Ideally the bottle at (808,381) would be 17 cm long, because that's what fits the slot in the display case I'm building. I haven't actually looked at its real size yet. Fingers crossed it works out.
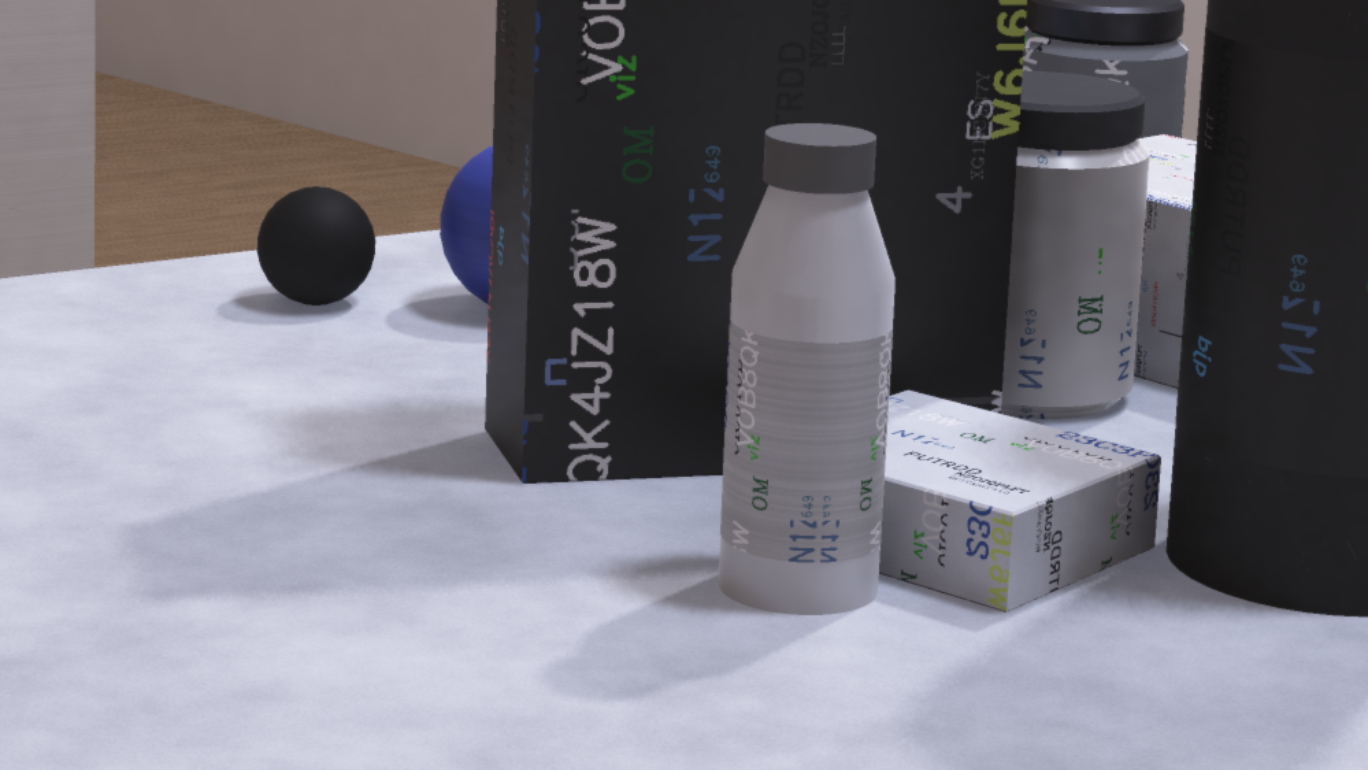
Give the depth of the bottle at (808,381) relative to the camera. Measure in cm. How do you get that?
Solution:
Physical size ~ 13.3 cm
Edges: (797, 614), (821, 123)
Size in pixels = sqrt((821 - 797)**2 + (614 - 123)**2) = 492 px
Focal length ~ 3160 px
Depth = focal length * physical size / size in pixels = 3160 * 13.3 / 492 = 85.4 cm
